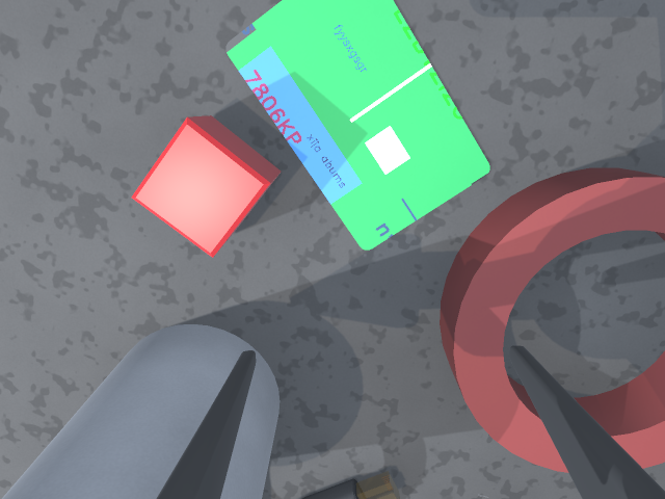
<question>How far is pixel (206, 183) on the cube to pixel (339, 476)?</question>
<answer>They're about 5.5 inches apart.</answer>
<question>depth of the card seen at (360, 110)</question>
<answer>6.5 inches or so.</answer>
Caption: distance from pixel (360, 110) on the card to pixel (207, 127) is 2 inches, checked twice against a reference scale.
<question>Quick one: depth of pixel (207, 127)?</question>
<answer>The camera is 5.7 inches from pixel (207, 127).</answer>
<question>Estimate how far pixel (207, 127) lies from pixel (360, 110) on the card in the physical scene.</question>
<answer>It's 2 inches.</answer>
